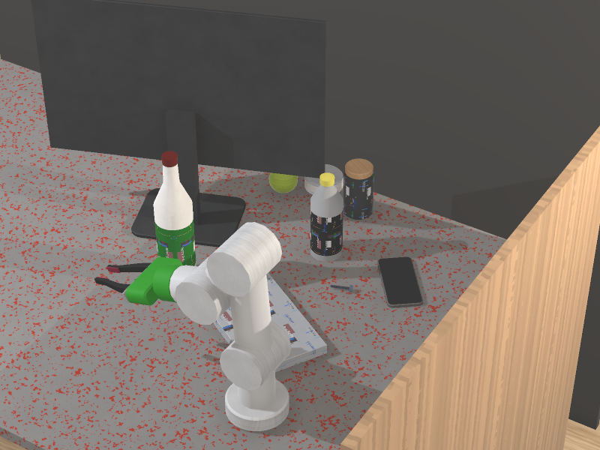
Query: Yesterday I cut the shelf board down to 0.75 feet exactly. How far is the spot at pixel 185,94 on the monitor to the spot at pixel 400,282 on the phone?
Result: Straight-line distance, the spot at pixel 185,94 on the monitor to the spot at pixel 400,282 on the phone: 1.9 feet.
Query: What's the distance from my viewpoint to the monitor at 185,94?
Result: The monitor at 185,94 sits 9.3 feet from the camera.
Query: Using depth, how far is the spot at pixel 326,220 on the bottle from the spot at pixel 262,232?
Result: Going straight from the spot at pixel 326,220 on the bottle to the spot at pixel 262,232 covers 1.6 feet.
